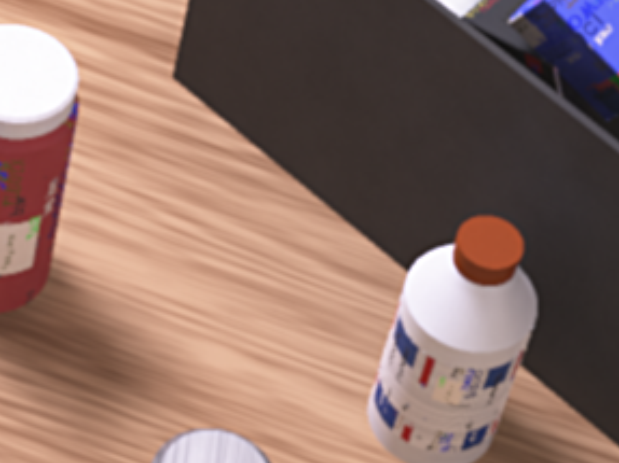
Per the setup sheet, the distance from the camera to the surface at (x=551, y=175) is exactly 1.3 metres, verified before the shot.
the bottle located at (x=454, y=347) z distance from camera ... 1.28 metres
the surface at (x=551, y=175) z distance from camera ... 1.3 metres
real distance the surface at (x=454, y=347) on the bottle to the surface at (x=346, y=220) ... 0.15 metres
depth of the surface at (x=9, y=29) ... 1.28 metres
